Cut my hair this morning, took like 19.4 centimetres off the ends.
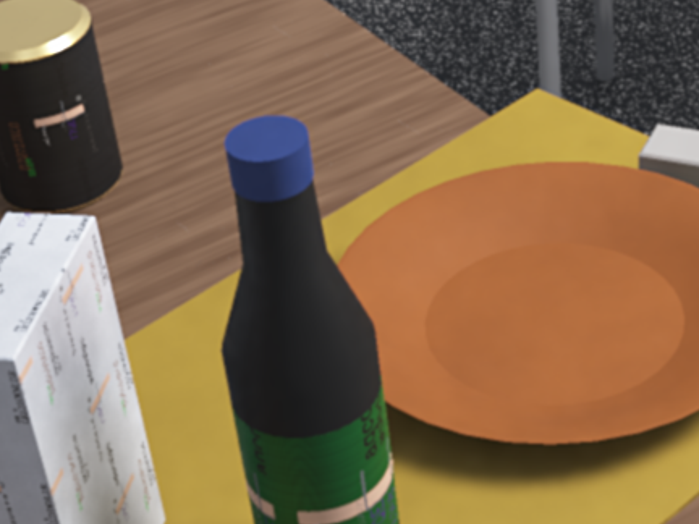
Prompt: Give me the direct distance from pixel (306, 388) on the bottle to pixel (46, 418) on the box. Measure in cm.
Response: about 10 centimetres

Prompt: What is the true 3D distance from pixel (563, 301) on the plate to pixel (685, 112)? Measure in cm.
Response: about 181.9 centimetres

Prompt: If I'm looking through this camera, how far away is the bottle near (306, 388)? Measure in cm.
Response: about 64.5 centimetres

